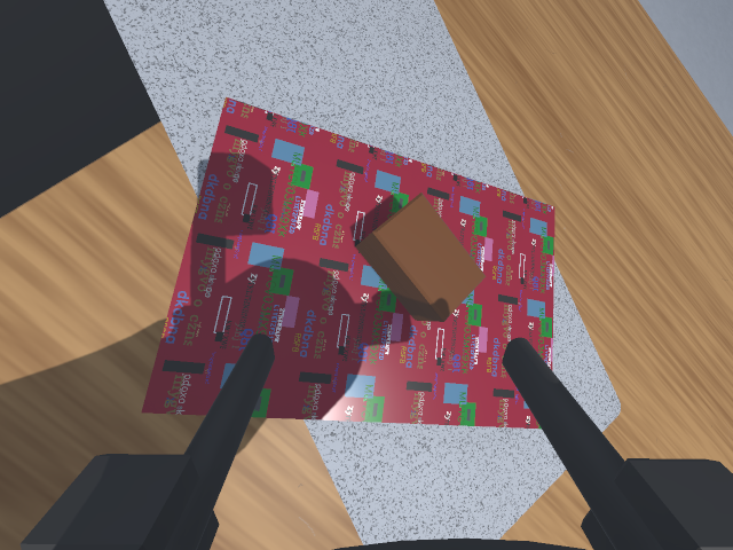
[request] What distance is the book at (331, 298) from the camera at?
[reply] 15.4 cm
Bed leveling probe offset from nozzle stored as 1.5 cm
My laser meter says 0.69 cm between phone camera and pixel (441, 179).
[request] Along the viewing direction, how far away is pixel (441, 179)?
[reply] 0.69 cm can't be right. It looks like about 18.7 cm.
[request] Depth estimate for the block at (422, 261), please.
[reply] 13.6 cm
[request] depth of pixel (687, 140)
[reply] 34.3 cm
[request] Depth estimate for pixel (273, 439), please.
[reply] 16.2 cm
